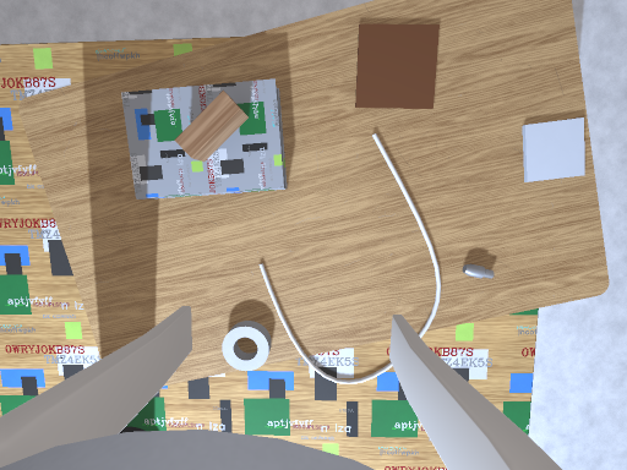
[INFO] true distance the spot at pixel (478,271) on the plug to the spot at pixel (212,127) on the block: 35.3 cm
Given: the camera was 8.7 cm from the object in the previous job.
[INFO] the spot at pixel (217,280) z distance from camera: 41.6 cm
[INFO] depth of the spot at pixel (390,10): 36.7 cm
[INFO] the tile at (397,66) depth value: 37 cm
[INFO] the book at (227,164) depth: 36.5 cm
